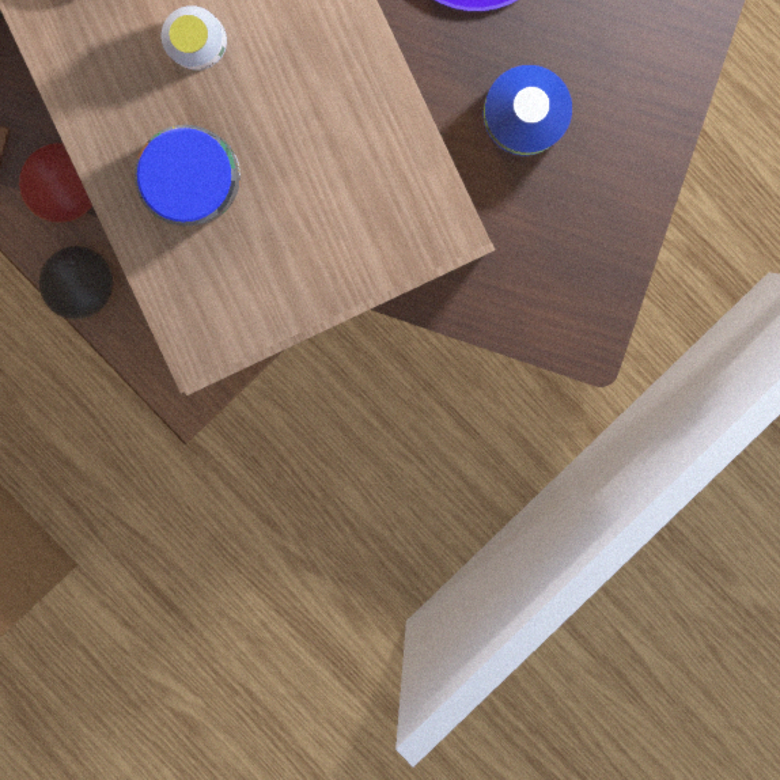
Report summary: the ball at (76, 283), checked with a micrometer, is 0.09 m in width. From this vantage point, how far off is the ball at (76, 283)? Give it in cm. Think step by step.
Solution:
Real span ≈ 9.0 cm (as stated)
Opposite edges: (40, 282), (112, 282)
Apparent span = 112 - 40 = 72 px
Focal length ≈ 4550 px
Distance = focal length * real span / apparent span = 4550 * 9.0 / 72 = 568.8 cm
